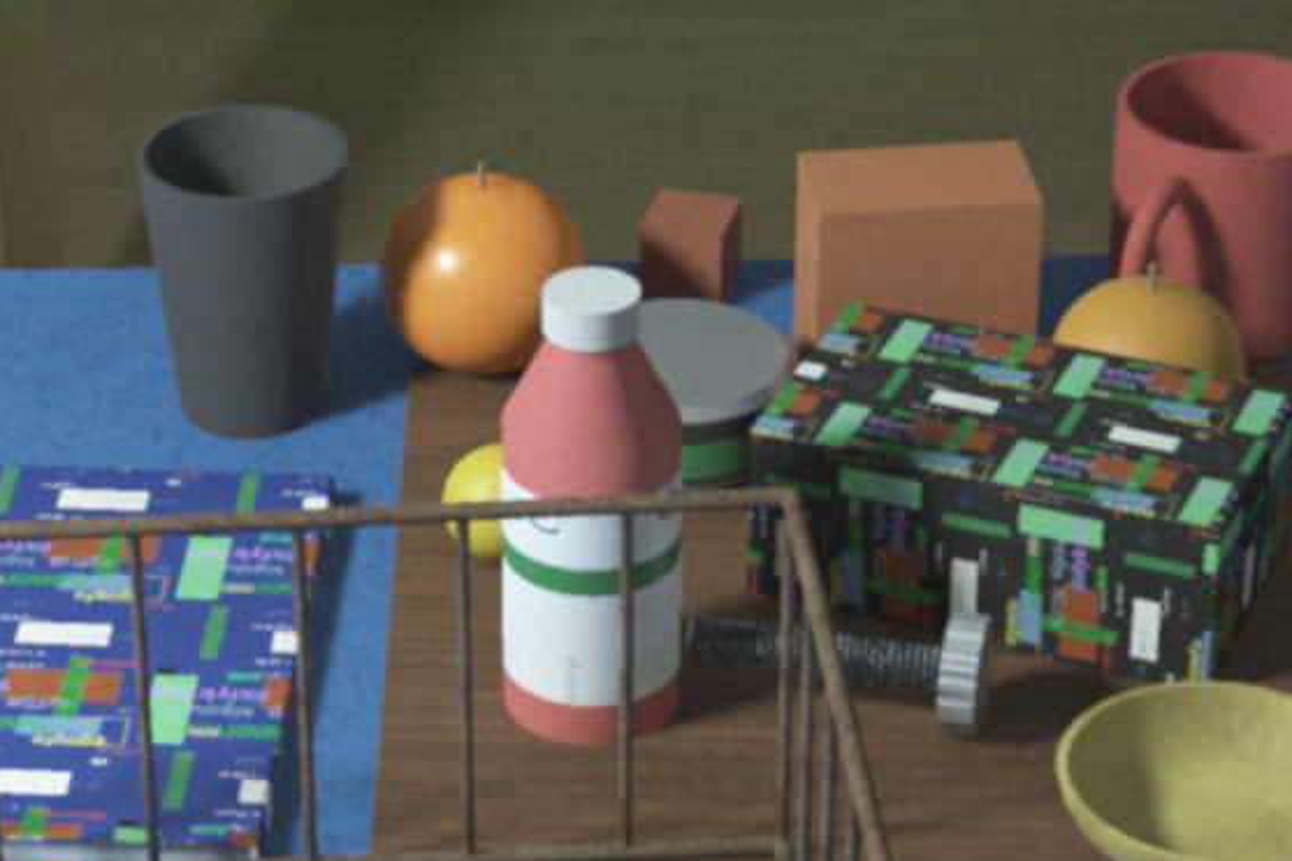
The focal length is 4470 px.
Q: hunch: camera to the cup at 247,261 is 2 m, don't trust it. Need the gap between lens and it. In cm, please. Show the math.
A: True size ≈ 12.0 cm
Endpoints: (241, 105), (241, 437)
Apparent size = 437 - 105 = 332 px
Depth = focal length * true size / apparent size = 4470 * 12.0 / 332 = 161.6 cm
